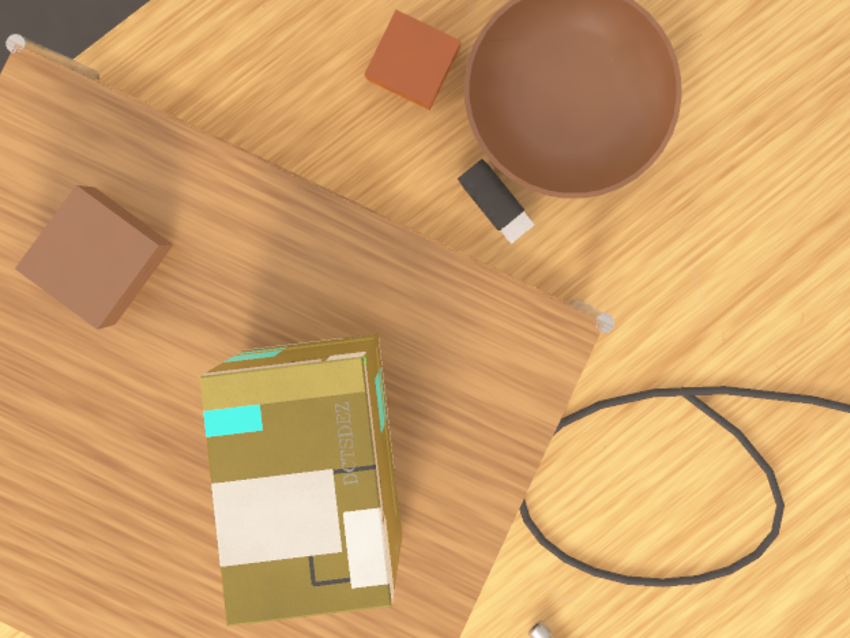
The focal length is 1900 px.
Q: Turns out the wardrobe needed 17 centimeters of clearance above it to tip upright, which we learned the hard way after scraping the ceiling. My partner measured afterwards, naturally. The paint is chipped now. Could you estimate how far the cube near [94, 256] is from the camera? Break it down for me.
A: True size ≈ 5.1 cm
Edges: (48, 223), (139, 290)
Apparent size = sqrt((139 - 48)^2 + (290 - 223)^2) = 113 px
Distance from the camera = focal length * true size / apparent size = 1900 * 5.1 / 113 = 85.8 cm
